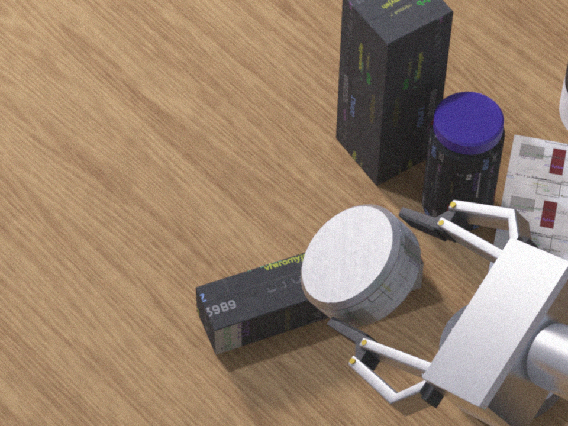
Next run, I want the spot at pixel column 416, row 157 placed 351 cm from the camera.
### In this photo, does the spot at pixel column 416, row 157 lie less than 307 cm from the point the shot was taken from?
yep

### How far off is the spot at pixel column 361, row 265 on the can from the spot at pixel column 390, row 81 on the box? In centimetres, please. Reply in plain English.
Close to 29 cm.

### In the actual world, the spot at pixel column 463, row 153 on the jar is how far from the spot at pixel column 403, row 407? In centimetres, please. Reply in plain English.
~36 cm

